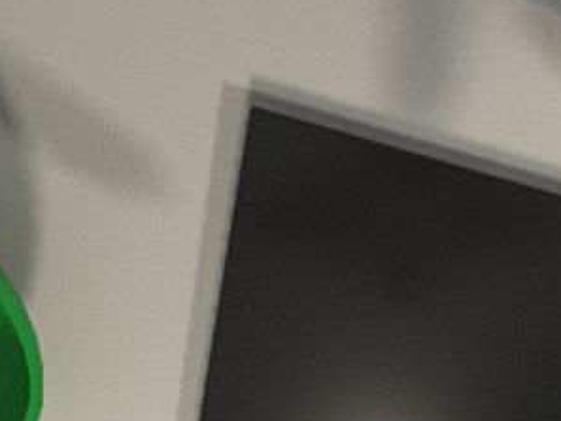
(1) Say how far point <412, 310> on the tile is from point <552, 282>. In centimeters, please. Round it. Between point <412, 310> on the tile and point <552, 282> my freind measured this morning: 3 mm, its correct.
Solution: 3 mm can't be right. It looks like about 3 cm.
